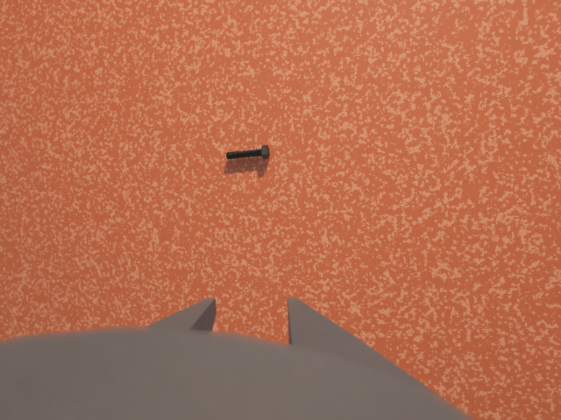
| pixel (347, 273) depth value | 21.2 cm. |
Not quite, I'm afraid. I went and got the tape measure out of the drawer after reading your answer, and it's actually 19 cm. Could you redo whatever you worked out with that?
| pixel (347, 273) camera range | 19 cm. |
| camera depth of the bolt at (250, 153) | 19.2 cm. |
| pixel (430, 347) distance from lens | 18.2 cm. |
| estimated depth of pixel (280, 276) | 19.9 cm. |
